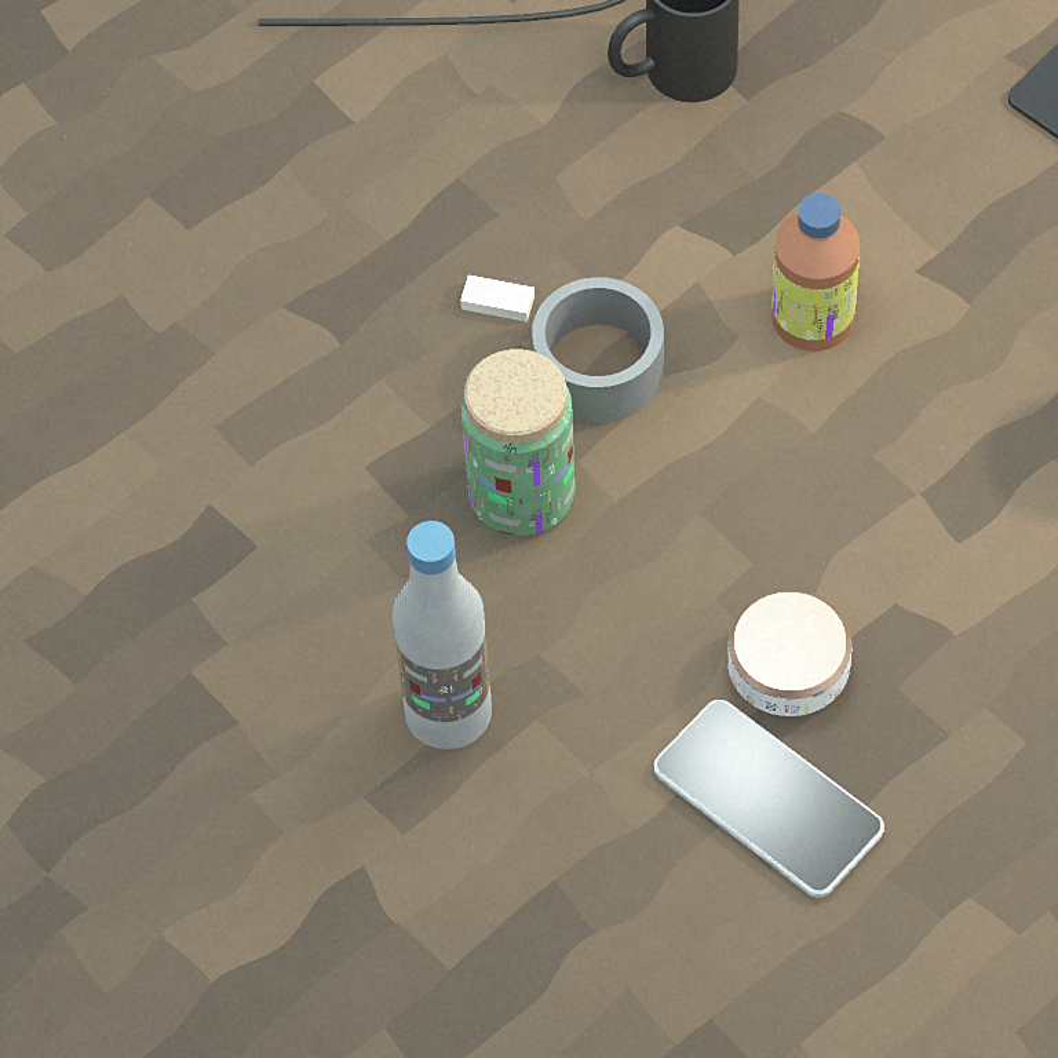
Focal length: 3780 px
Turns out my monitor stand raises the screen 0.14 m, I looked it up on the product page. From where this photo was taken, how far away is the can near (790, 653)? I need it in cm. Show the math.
Actual span: about 8.4 cm
Endpoints: (728, 652), (850, 652)
Span in pixels = 850 - 728 = 122 px
Distance from the camera = focal length * actual span / span in pixels = 3780 * 8.4 / 122 = 260.3 cm
